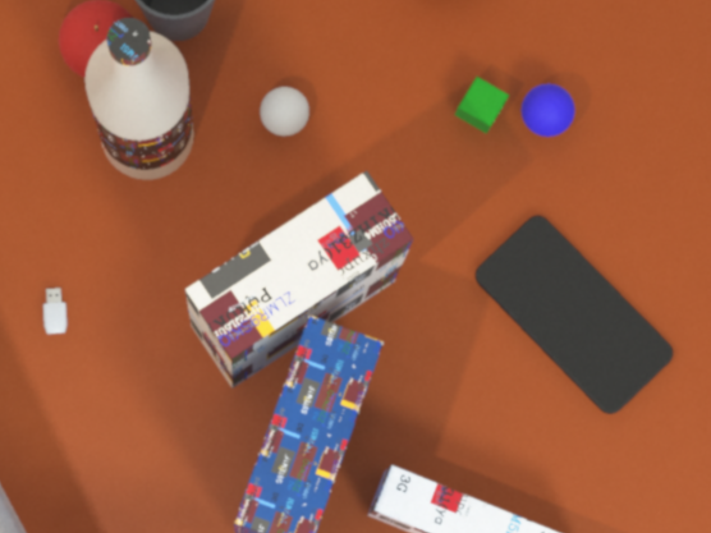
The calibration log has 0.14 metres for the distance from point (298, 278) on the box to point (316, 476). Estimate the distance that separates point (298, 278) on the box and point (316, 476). I get 0.14 metres.
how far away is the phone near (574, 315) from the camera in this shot 1.75 metres.
